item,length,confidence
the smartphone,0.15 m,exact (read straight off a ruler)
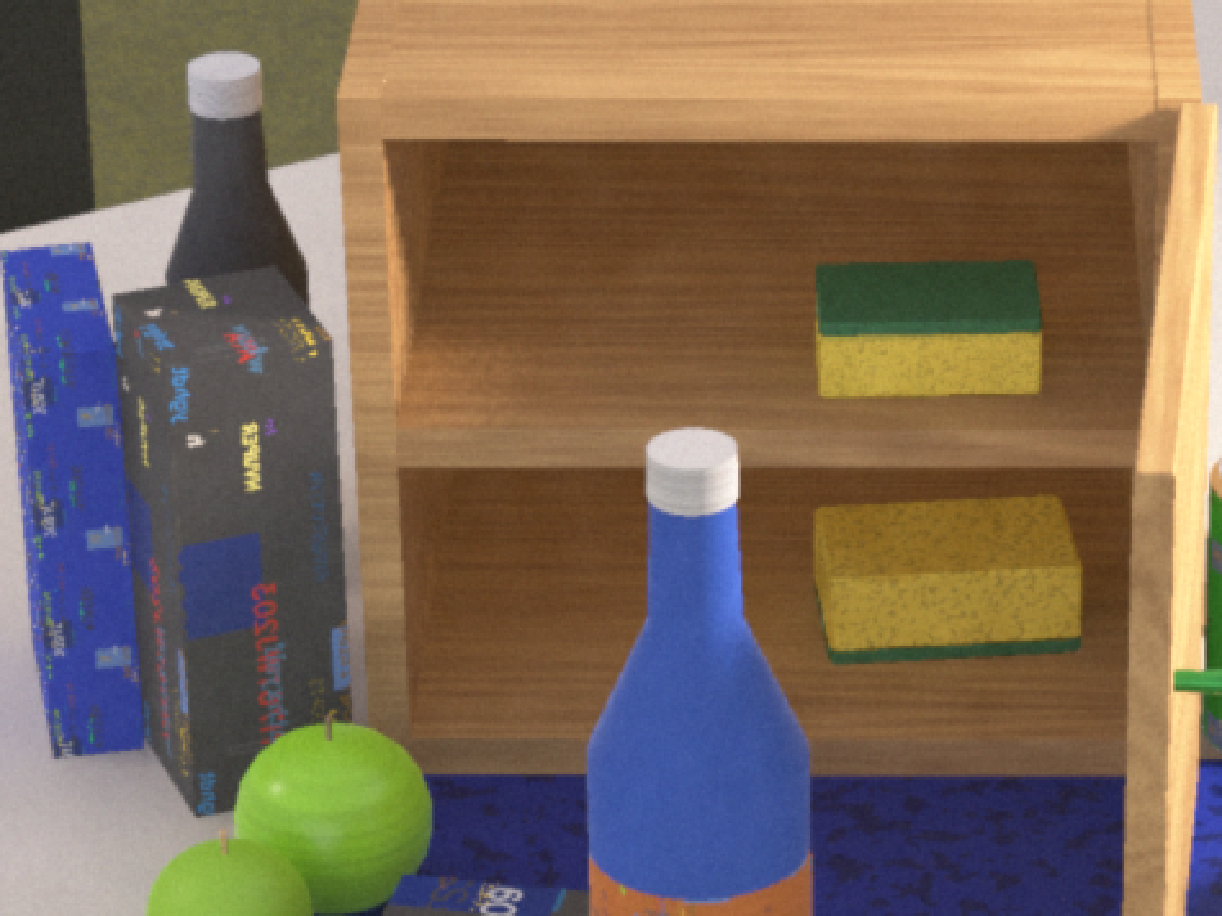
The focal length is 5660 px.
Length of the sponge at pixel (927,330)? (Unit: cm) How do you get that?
Distance ≈ 221.0 cm
Opposite edges: (816, 331), (1040, 327)
Apparent size = √((1040 − 816)² + (331 − 327)²) = 224 px
Physical size = distance × apparent size ÷ focal length = 221.0 × 224 ÷ 5660 = 8.7 cm
